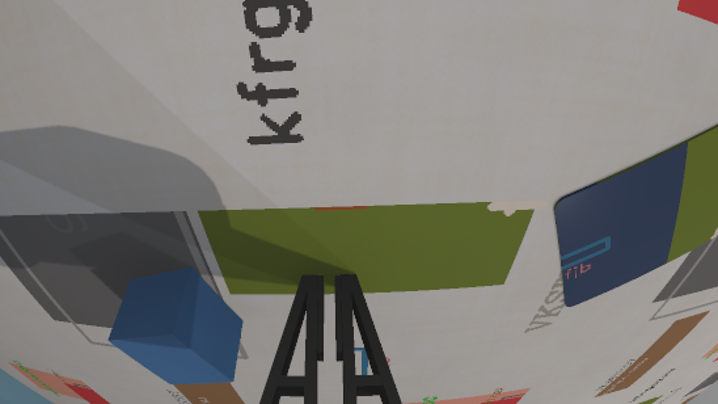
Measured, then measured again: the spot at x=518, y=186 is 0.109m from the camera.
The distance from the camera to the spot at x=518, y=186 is 0.109m.
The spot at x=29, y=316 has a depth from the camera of 0.158m.
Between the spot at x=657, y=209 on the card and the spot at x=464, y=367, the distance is 0.126m.
